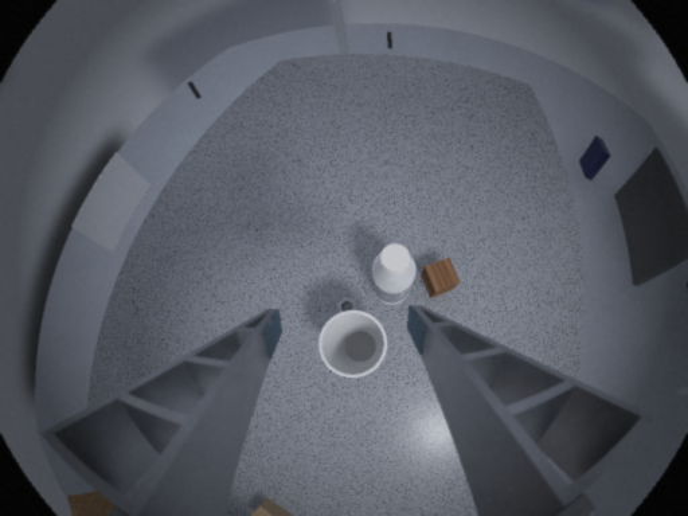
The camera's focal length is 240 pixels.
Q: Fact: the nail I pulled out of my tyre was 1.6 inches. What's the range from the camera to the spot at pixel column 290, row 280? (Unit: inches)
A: Maybe 14.8 inches.
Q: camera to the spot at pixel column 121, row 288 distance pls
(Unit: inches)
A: It's about 17.4 inches away.
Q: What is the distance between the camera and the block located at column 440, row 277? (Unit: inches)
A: Maybe 11.8 inches.
